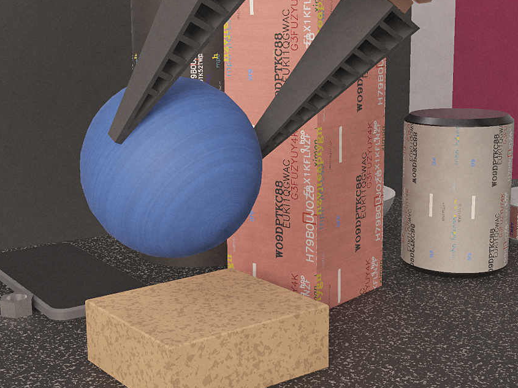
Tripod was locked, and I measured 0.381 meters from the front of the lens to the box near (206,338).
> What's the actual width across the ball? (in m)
Approximately 0.061 m
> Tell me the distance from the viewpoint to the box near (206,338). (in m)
0.381 m
